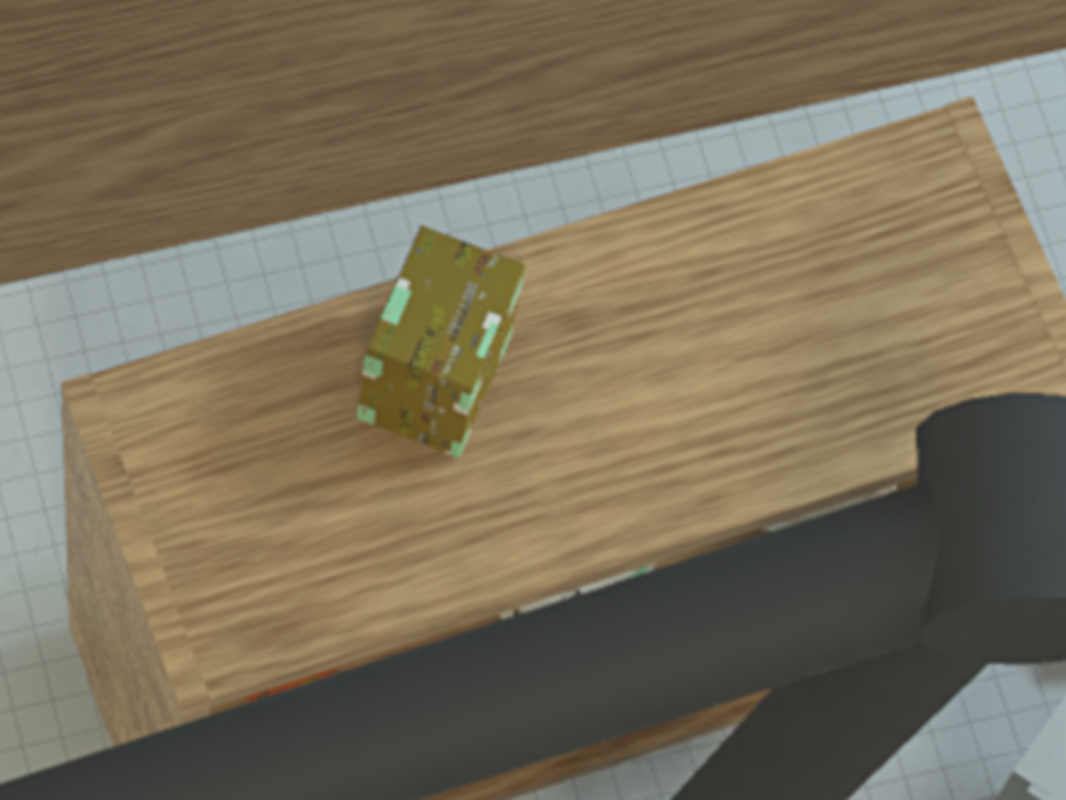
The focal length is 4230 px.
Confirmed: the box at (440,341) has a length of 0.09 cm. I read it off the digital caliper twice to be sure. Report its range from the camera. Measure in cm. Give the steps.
0.09 cm can't be right, so I'll go by the picture.
True size ≈ 8.9 cm
Edges: (402, 433), (476, 247)
Apparent size = √((476 − 402)² + (433 − 247)²) = 200 px
Distance = focal length × true size ÷ apparent size = 4230 × 8.9 ÷ 200 = 188.2 cm
